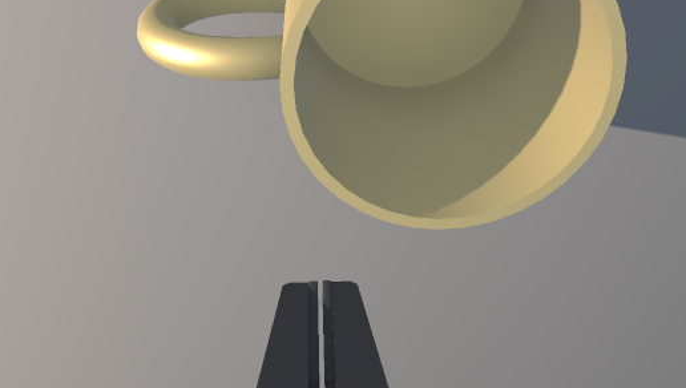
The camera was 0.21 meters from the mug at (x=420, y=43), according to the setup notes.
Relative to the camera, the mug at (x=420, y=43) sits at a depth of 0.21 meters.
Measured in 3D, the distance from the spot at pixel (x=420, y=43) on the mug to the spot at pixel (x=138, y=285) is 0.114 meters.
